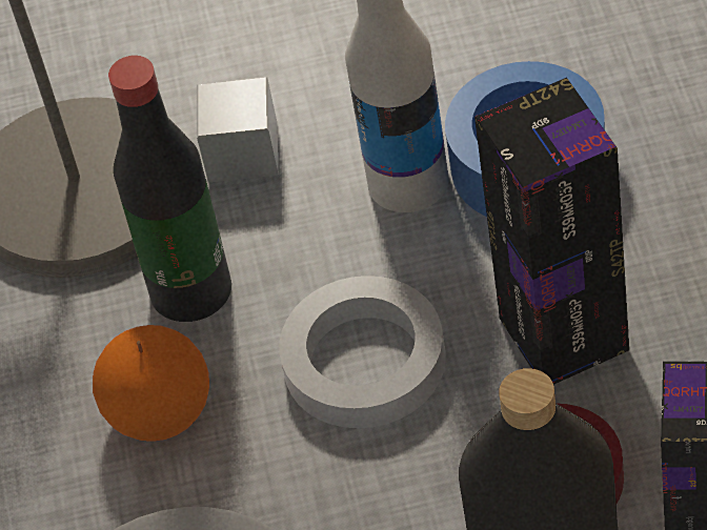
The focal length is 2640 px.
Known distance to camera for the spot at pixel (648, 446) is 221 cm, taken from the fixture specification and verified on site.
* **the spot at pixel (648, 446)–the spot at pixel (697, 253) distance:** 21 cm
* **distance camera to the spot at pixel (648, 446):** 221 cm
